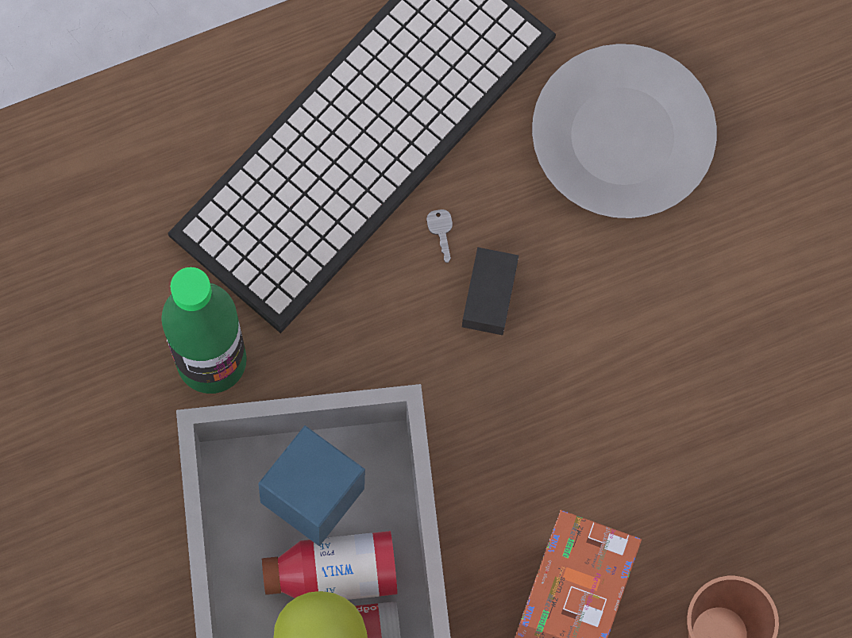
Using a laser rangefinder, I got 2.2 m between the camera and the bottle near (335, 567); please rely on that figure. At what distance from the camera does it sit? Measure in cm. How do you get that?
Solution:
Distance ≈ 220.0 cm (as stated)
So the depth is 220.0 cm.
